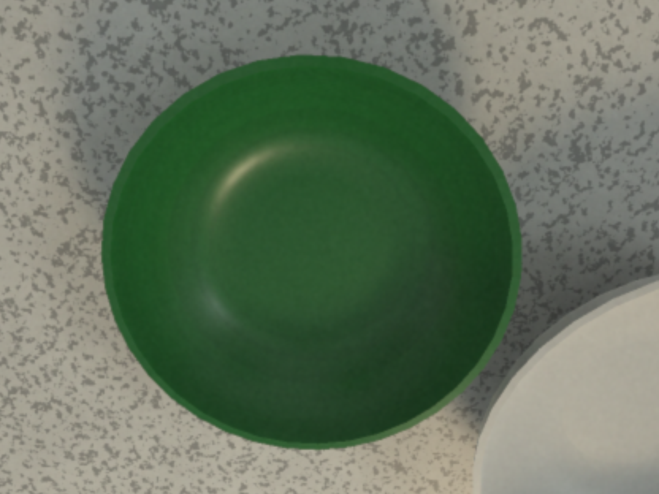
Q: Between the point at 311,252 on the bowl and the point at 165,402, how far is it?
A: 96 millimetres
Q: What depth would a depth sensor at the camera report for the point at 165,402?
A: 251 millimetres
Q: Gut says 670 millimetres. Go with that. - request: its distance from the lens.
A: 251 millimetres
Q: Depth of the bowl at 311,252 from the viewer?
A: 225 millimetres
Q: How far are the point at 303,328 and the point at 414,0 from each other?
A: 122 millimetres
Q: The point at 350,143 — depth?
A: 209 millimetres
